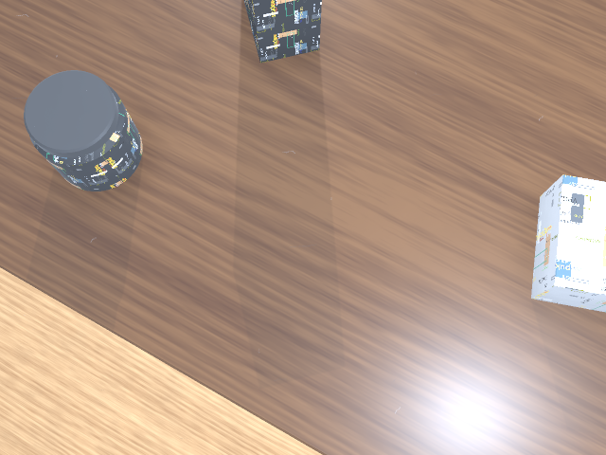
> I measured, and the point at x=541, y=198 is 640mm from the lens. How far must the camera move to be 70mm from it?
That would be 570mm.
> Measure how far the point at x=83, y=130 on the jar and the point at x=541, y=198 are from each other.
432mm
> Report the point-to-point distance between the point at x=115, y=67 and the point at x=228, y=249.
234mm
